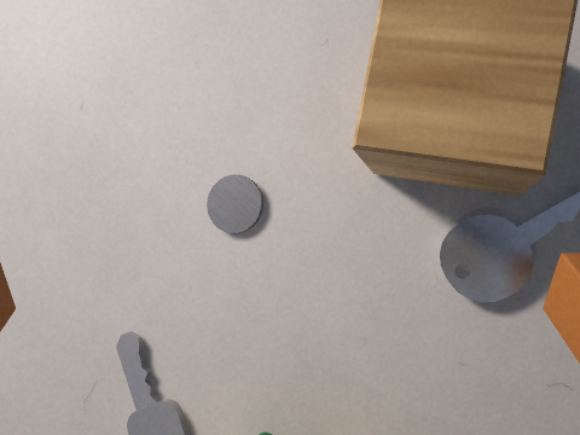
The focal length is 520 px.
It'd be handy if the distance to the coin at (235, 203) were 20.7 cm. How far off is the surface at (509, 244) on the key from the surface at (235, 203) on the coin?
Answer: about 8 cm
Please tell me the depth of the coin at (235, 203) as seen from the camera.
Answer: about 16.2 cm
